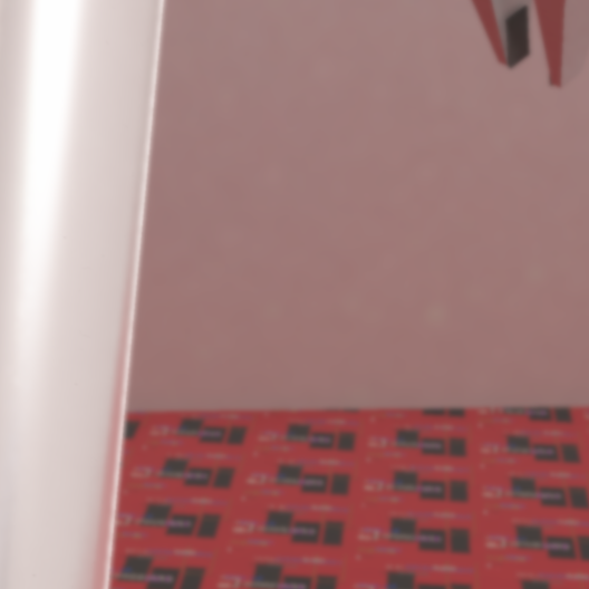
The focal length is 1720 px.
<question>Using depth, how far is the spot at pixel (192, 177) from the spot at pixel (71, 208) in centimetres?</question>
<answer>305.3 cm</answer>
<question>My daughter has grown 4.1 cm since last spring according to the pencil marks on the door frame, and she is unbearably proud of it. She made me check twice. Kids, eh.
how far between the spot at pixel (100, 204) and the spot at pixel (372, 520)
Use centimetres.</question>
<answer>272.2 cm</answer>
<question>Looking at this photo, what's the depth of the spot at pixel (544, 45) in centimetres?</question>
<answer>58.7 cm</answer>
